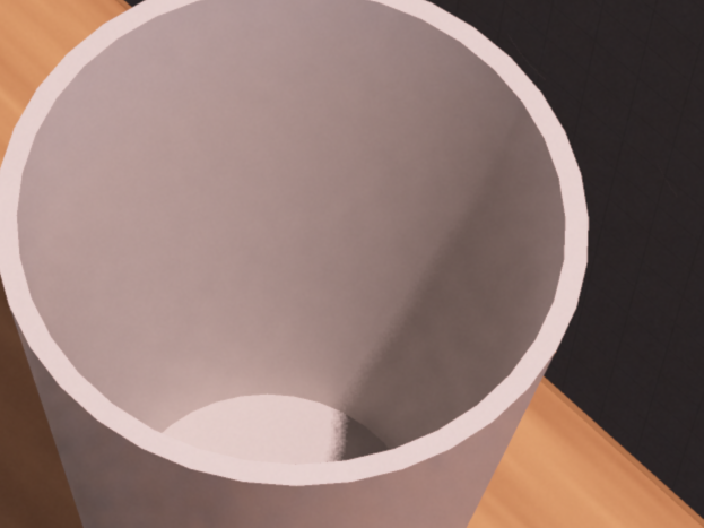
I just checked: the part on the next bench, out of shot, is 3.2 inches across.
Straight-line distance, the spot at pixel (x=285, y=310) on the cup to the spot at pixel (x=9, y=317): 2.1 inches.
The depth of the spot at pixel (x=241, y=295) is 19.8 inches.
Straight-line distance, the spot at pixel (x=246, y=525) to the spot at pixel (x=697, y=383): 18.2 inches.
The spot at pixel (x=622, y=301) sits 34.5 inches from the camera.
